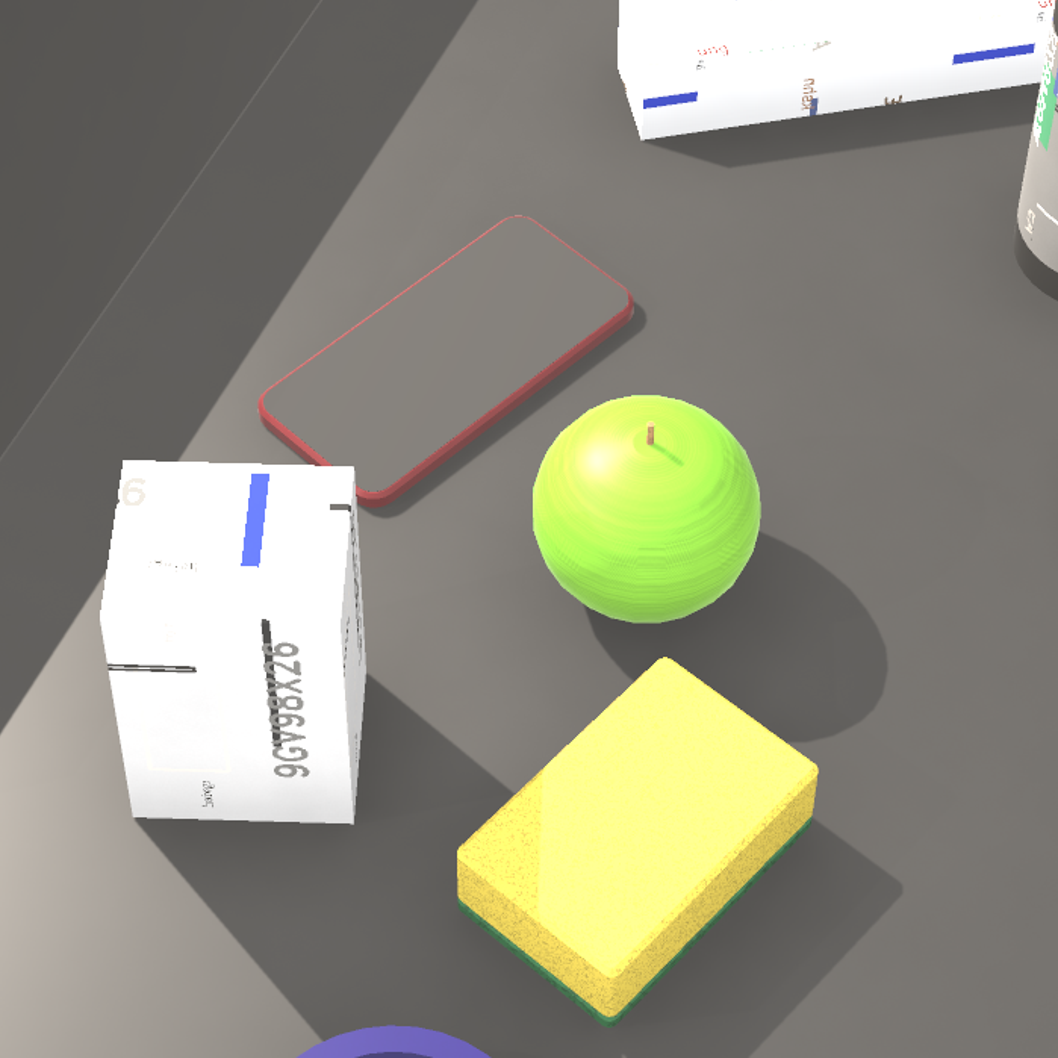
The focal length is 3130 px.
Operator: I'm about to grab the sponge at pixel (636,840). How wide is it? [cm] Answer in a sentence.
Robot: In reality, the sponge at pixel (636,840) is 7.4cm wide.
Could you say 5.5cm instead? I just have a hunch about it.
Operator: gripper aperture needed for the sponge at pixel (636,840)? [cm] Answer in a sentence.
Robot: Width-wise, the sponge at pixel (636,840) comes in at 7.4cm.
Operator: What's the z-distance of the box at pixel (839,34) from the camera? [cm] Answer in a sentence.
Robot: The distance between the lens and the box at pixel (839,34) is 124.3cm.
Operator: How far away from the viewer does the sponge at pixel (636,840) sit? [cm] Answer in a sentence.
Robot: The sponge at pixel (636,840) sits 100.6cm from the camera.
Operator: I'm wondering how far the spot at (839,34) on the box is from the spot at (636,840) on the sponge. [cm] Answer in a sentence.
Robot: The direct distance between the spot at (636,840) on the sponge and the spot at (839,34) on the box works out to 37.7cm.
